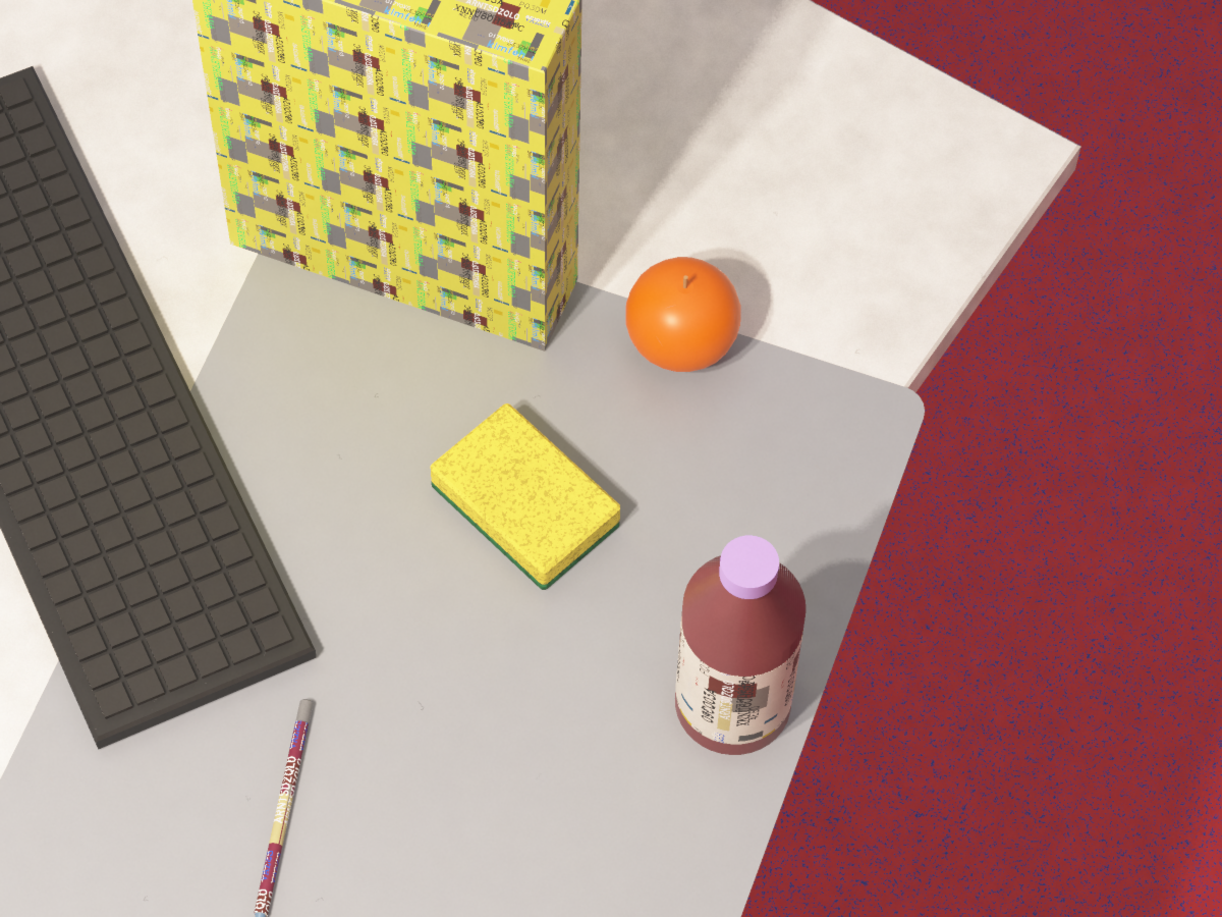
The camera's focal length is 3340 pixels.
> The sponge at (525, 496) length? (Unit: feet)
0.3
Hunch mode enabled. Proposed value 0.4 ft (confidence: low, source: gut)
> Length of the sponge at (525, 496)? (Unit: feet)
0.3
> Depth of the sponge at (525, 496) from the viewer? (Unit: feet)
6.2
